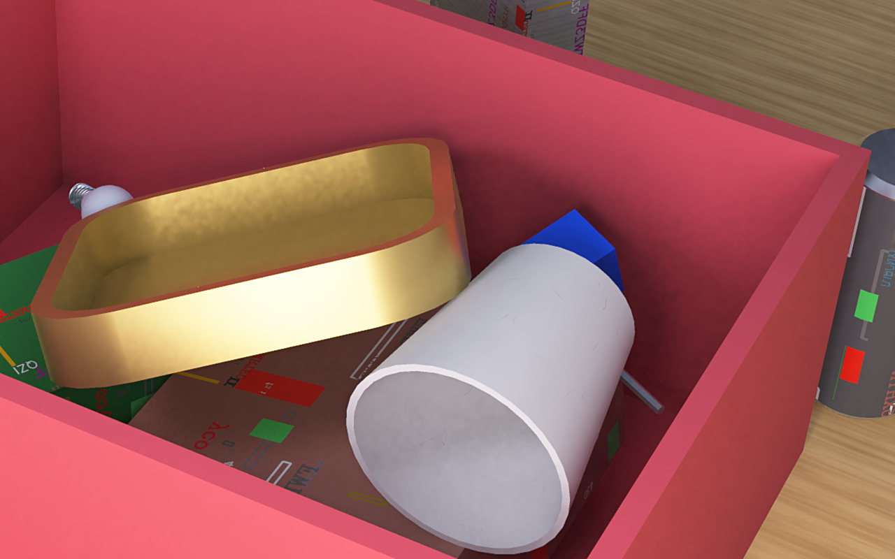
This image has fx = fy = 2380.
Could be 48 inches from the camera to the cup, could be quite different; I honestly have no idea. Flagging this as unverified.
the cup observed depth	36 inches
